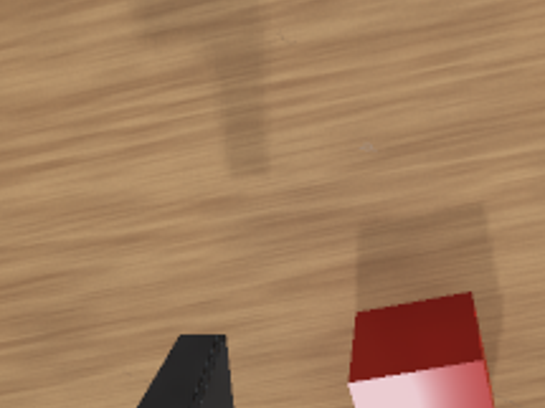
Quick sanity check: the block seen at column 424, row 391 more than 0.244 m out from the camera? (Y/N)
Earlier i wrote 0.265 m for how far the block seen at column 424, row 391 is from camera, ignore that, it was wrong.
N

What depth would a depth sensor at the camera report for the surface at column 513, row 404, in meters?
0.196 m

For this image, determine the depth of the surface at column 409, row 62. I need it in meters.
0.166 m

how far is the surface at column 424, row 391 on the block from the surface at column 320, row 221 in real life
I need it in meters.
0.046 m

